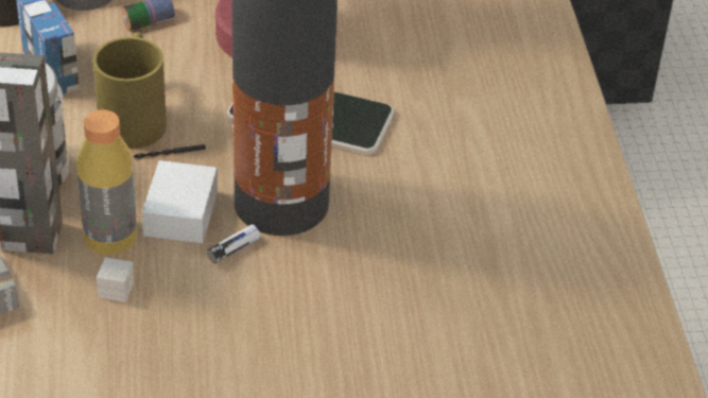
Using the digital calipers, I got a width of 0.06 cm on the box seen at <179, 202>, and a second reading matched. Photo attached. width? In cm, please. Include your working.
0.06 cm can't be right, so I'll go by the picture.
Distance from the camera: about 147.8 cm
Edge pixels: (146, 197), (212, 205)
Size in pixels = sqrt((212 - 146)^2 + (205 - 197)^2) = 66 px
Focal length: about 1650 px
True size = distance from the camera * size in pixels / focal length = 147.8 * 66 / 1650 = 5.9 cm
